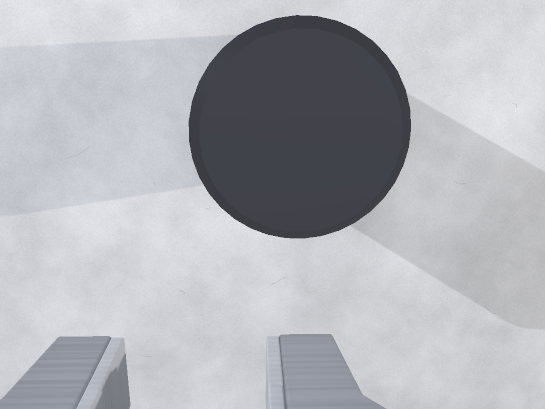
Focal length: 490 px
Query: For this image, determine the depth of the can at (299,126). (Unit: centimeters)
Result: 15.7
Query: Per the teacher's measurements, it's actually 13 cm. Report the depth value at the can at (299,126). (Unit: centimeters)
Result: 13
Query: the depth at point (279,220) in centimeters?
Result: 13.7
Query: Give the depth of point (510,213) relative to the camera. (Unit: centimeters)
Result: 23.7
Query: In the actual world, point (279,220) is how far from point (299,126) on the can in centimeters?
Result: 2.7
